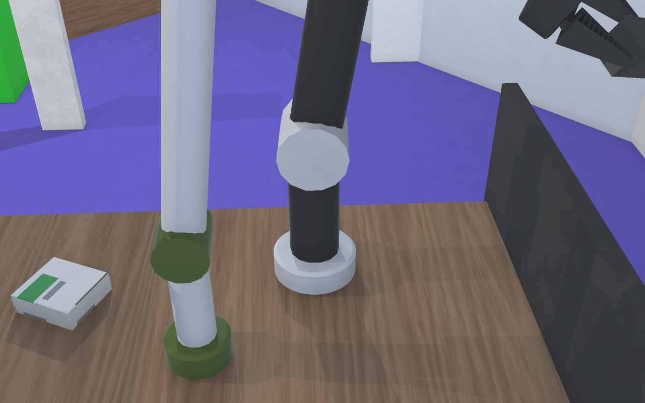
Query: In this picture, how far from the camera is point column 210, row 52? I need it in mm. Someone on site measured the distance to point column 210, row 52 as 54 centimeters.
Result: 540 millimetres
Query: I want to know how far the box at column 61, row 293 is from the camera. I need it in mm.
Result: 783 millimetres
